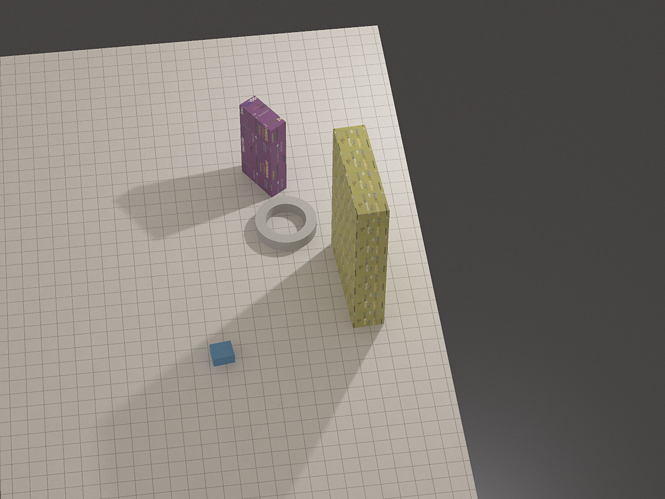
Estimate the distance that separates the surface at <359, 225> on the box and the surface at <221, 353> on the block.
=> Around 36 cm.
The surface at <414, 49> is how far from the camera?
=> Around 480 cm.
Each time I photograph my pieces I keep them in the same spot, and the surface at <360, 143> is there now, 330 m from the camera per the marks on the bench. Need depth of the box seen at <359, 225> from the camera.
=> Around 322 cm.
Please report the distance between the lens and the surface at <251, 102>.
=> Around 354 cm.
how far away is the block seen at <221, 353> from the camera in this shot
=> Around 337 cm.
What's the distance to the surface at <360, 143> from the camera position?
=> 330 m can't be right. It looks like about 330 cm.
